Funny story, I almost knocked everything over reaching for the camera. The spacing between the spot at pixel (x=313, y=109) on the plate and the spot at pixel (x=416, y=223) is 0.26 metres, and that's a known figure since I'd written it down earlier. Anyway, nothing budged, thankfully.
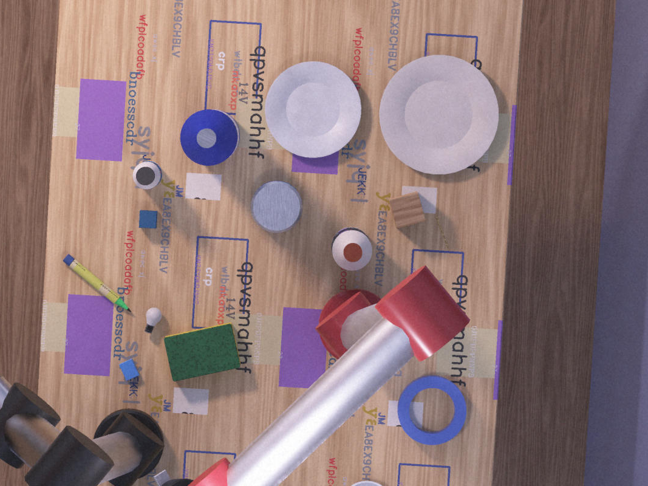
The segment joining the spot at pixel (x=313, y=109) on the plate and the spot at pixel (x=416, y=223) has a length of 0.26 metres.
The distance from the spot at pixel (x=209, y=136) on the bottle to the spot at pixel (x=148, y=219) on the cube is 0.34 metres.
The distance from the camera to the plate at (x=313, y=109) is 4.42 metres.
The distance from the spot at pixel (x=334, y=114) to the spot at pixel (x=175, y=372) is 0.51 metres.
